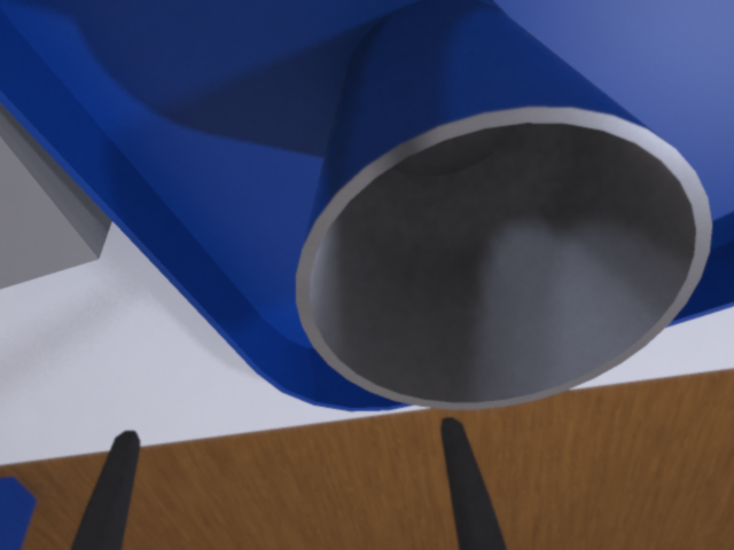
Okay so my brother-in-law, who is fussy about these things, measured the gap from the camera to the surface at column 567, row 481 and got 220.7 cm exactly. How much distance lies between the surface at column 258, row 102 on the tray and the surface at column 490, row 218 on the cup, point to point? 8.1 cm
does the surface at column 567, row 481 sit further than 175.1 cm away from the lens yes
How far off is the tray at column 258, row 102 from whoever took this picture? 20.2 cm
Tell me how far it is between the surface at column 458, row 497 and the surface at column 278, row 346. 15.8 cm
